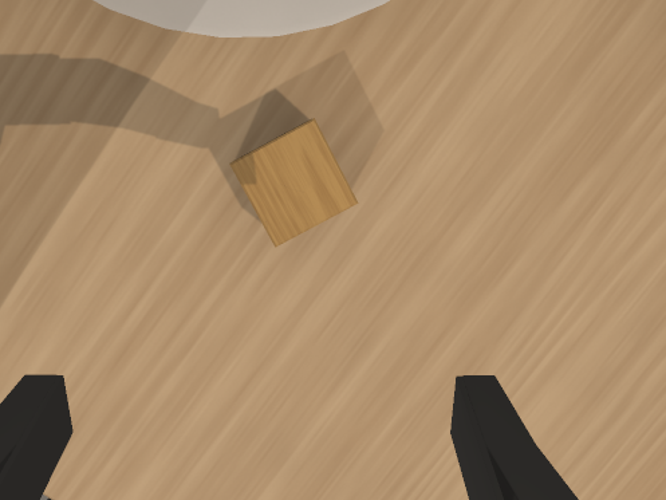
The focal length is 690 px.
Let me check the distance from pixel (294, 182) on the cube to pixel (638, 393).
It comes to 180mm.

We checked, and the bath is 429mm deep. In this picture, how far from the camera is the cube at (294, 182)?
244mm from the camera.

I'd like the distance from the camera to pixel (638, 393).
The depth is 305mm.

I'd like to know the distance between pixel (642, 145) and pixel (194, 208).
About 183mm.

